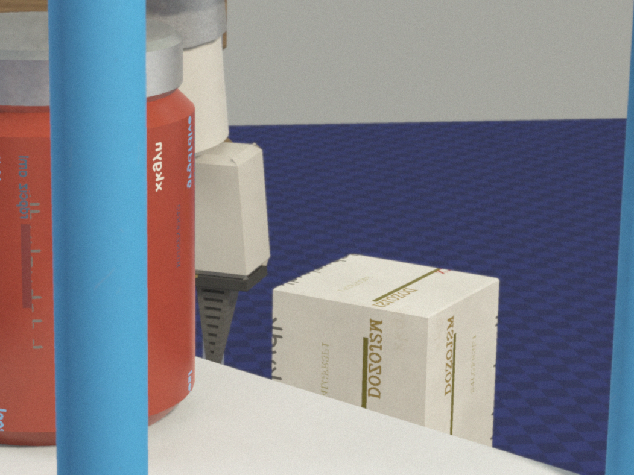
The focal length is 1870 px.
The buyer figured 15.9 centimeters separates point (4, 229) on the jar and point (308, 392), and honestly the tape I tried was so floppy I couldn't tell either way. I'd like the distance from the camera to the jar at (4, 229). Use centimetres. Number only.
44.8
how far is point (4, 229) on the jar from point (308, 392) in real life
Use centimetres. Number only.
10.6
